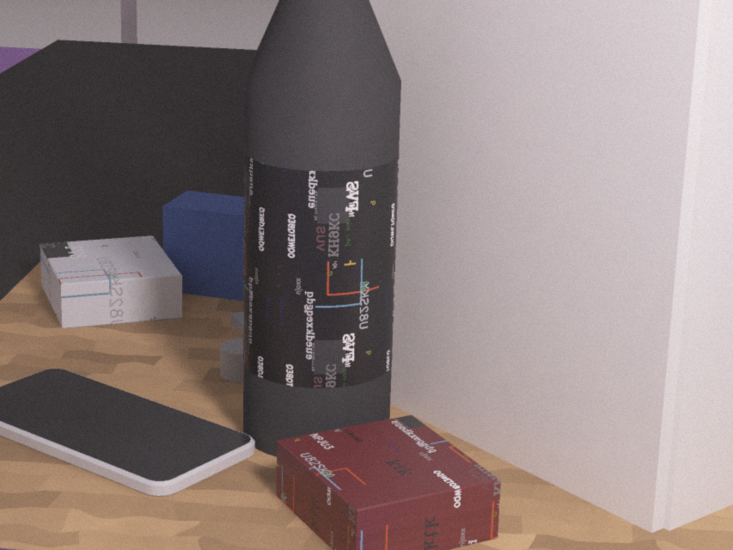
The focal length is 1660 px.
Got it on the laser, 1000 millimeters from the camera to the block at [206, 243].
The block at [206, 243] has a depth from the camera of 1000 millimeters.
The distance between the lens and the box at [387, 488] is 699 millimeters.
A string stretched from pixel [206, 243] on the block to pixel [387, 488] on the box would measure 336 millimeters.
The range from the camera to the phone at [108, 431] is 798 millimeters.
